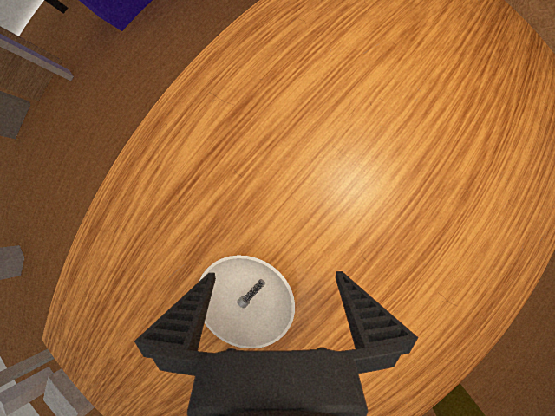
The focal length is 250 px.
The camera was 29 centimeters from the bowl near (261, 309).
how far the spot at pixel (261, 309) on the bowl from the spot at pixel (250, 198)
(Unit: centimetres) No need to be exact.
14
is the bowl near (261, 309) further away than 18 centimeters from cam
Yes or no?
Yes.
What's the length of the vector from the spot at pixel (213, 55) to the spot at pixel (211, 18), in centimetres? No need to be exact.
125
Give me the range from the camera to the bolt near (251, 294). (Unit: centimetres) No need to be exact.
28
